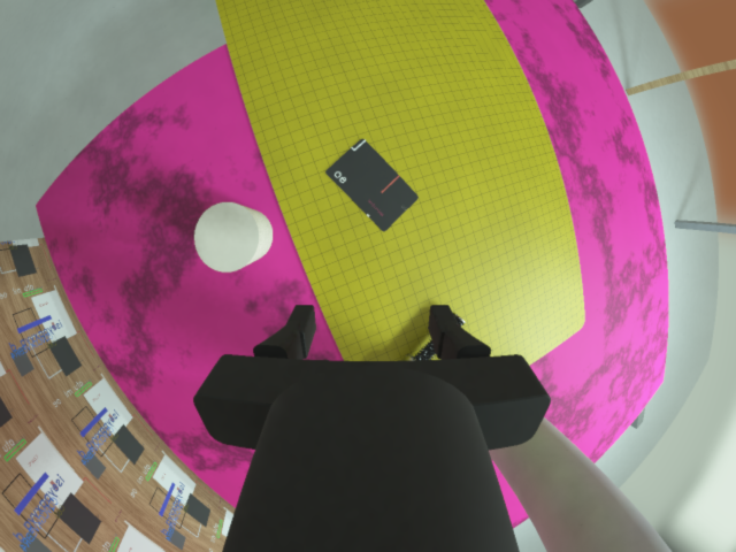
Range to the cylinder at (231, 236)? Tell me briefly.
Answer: 201 millimetres, roughly.
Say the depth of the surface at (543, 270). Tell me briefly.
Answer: The surface at (543, 270) sits about 343 millimetres away.
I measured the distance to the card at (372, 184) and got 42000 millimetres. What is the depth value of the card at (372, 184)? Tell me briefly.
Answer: That 42000 millimetres doesn't fit this picture. I'd estimate 285 millimetres.
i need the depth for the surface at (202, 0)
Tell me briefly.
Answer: Estimated at 727 millimetres.
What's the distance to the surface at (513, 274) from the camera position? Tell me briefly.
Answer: The depth is 334 millimetres.
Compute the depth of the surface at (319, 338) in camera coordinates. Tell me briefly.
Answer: Depth: 303 millimetres.
